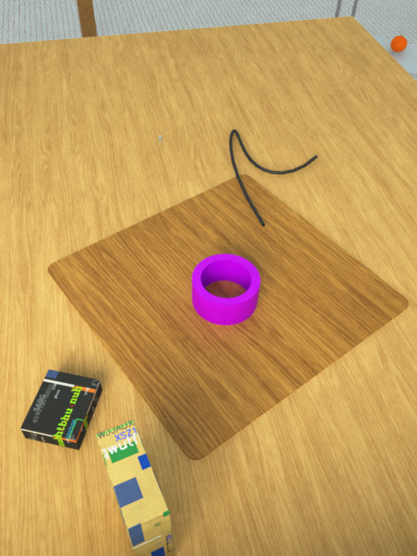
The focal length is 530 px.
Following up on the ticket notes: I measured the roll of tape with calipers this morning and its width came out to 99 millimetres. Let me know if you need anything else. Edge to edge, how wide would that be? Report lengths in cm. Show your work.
Physical span = 9.9 cm, as given
Answer: 9.9 cm
